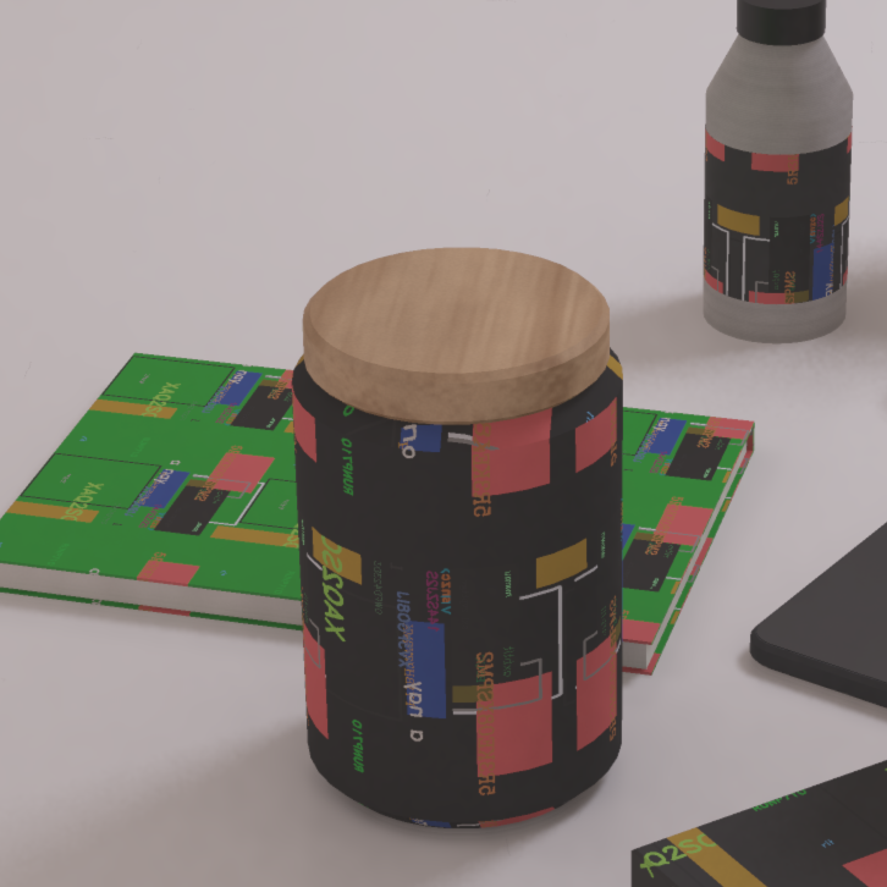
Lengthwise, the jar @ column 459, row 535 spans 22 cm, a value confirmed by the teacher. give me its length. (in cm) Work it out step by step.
Real span = 22.0 cm (given)
There's nothing to calculate: the length is 22.0 cm.
